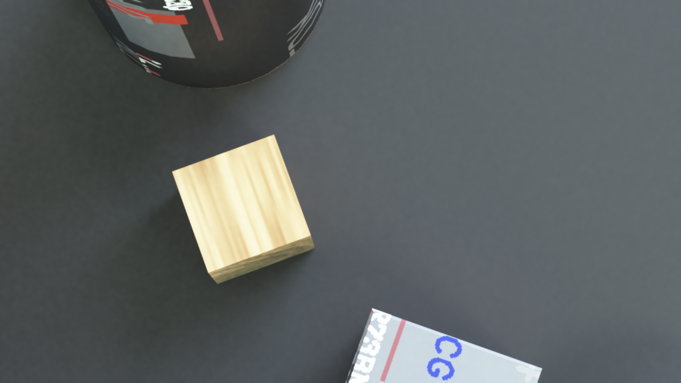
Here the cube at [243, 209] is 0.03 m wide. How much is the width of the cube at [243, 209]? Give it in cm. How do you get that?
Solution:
True size ≈ 3.0 cm (given)
So the width is 3.0 cm.
